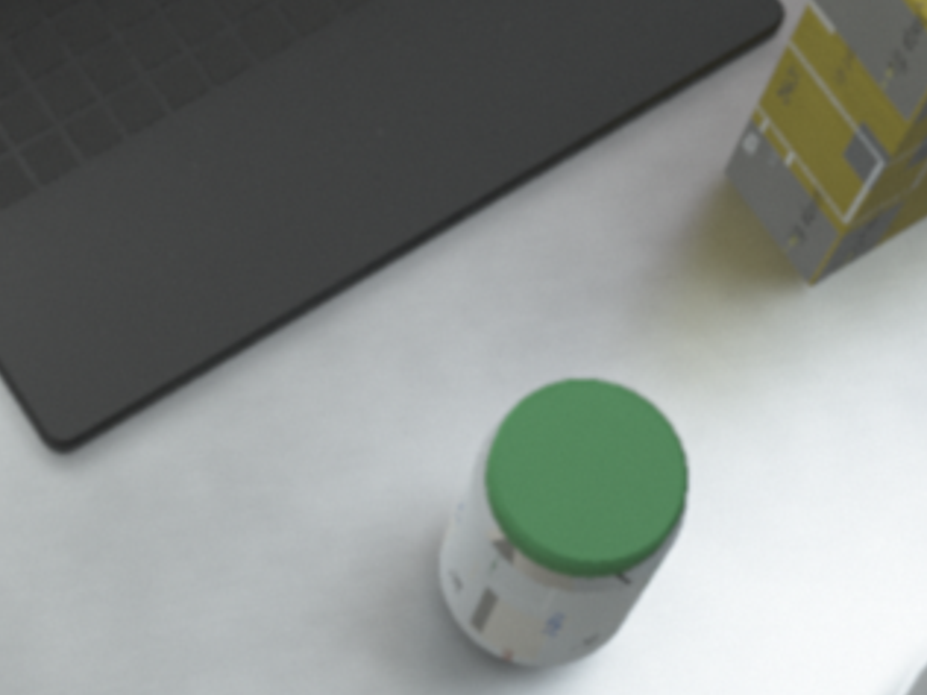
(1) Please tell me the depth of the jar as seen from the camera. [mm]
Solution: Somewhere near 1001 mm.
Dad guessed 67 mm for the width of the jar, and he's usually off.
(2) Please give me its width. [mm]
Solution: About 68 mm.
